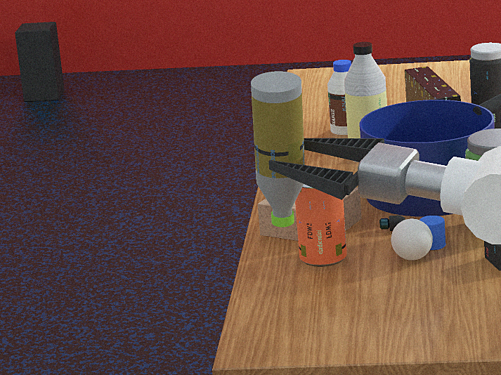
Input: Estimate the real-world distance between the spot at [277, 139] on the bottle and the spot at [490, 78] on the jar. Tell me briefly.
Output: About 0.7 metres.
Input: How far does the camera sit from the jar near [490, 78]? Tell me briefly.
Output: Around 2.8 metres.
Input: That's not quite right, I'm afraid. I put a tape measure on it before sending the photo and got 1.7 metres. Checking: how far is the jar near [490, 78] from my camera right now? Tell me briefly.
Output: That's 1.7 metres.
